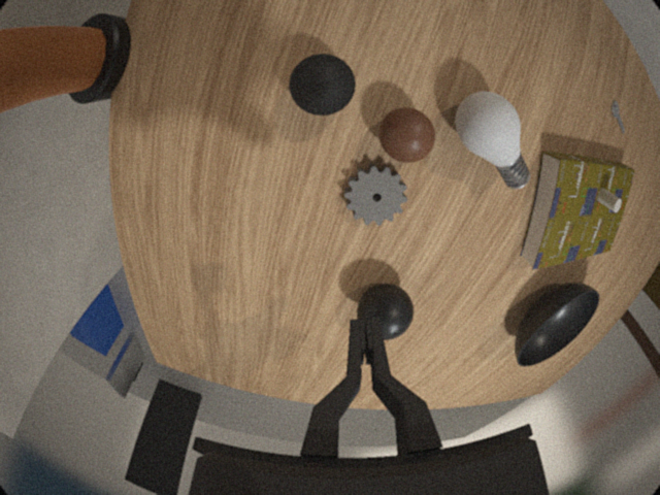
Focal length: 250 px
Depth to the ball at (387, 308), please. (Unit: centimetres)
About 21.2 cm.
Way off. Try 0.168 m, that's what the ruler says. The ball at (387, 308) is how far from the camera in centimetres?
16.8 cm, going by the figure you gave.
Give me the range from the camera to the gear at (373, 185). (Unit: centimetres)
It's 14.8 cm away.
